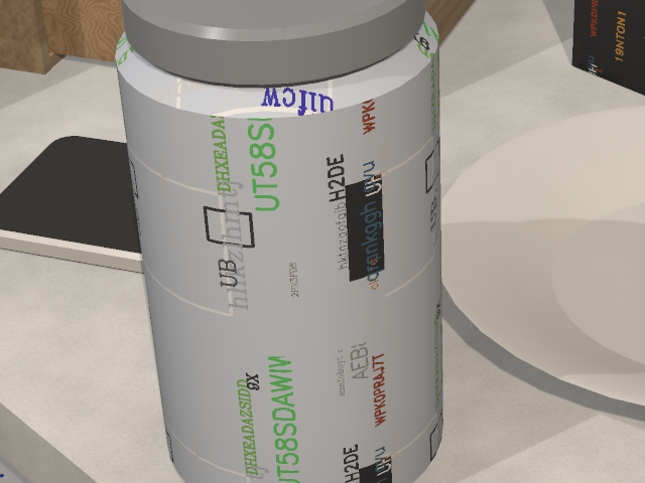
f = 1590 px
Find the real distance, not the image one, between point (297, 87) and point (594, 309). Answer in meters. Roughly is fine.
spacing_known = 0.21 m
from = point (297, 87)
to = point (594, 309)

0.21 m

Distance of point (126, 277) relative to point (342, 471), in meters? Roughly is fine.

0.17 m

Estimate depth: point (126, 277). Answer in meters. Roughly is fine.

0.63 m

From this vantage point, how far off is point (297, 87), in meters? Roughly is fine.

0.42 m

